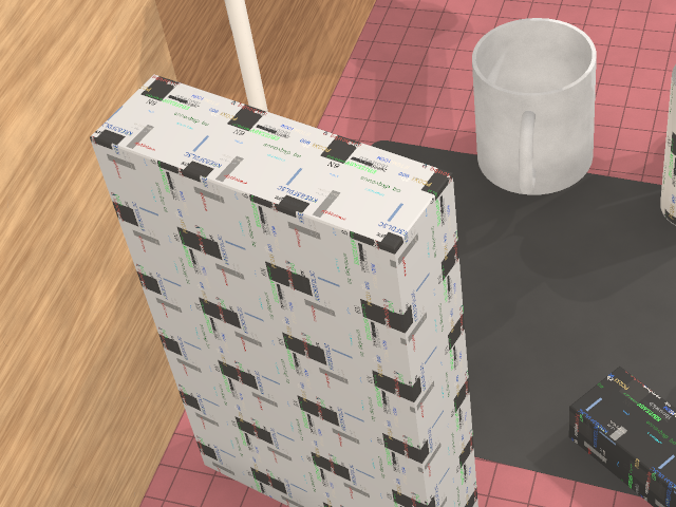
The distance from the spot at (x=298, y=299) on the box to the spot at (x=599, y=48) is 56 cm.
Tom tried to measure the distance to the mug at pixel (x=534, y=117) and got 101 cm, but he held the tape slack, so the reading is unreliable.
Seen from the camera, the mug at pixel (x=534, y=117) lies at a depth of 93 cm.
